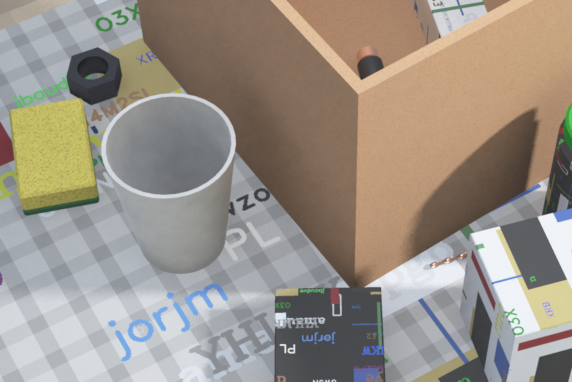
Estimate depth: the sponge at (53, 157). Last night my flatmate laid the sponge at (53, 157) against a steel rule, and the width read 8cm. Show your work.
Physical size ~ 8.0 cm (from the question)
Endpoints: (15, 163), (91, 150)
Apparent size = sqrt((91 - 15)**2 + (163 - 150)**2) = 77 px
Focal length ~ 1410 px
Depth = focal length * physical size / apparent size = 1410 * 8.0 / 77 = 146.5 cm
